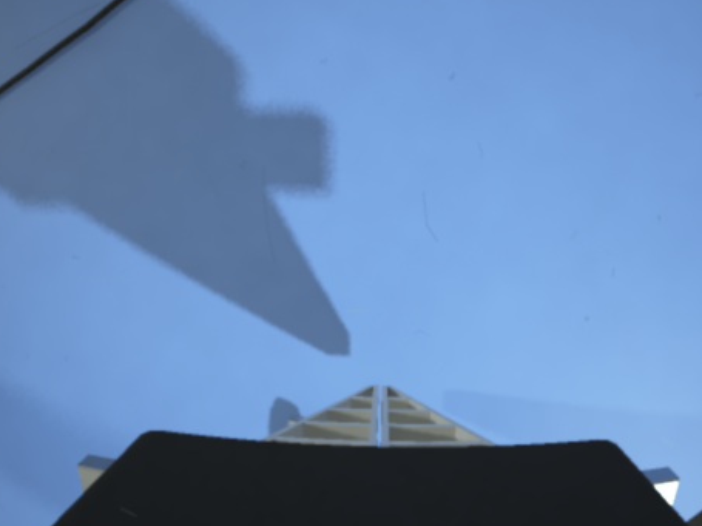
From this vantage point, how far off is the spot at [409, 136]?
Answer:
Approximately 16 cm.
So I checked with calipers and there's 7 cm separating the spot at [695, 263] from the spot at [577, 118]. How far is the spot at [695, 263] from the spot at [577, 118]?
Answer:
7 cm.
